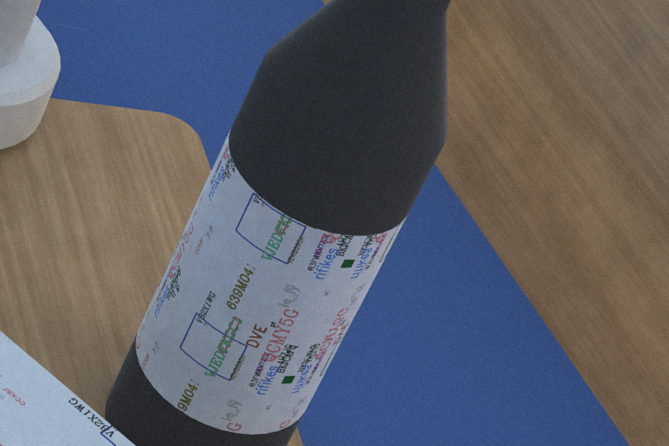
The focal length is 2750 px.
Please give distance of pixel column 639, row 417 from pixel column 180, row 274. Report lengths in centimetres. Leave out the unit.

39

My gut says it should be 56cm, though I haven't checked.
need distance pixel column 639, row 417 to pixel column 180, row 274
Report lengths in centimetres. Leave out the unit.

39

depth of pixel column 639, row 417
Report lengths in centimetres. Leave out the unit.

139.3

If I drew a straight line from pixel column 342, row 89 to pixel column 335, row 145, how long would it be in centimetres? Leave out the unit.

2.1

